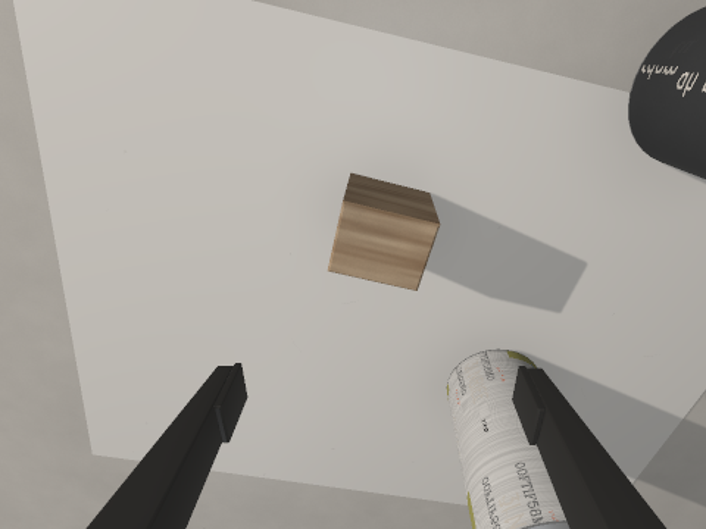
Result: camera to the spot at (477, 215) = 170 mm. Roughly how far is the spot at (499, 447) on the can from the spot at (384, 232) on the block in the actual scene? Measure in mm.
95 mm
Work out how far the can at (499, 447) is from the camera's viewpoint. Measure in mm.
153 mm
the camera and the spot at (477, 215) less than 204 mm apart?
yes
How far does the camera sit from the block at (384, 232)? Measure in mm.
137 mm
